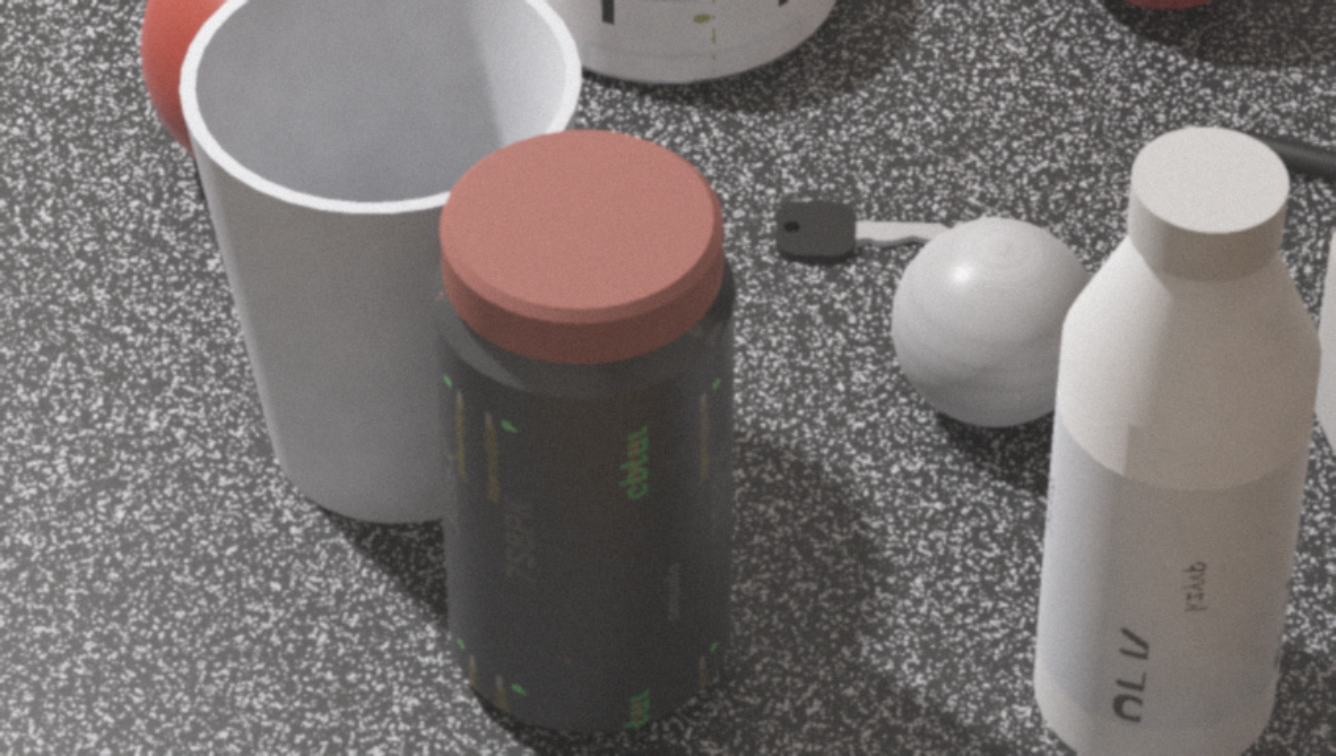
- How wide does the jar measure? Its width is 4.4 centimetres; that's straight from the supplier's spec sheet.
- 4.4 centimetres
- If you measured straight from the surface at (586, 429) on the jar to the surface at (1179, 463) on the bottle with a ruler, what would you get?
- 8.6 centimetres
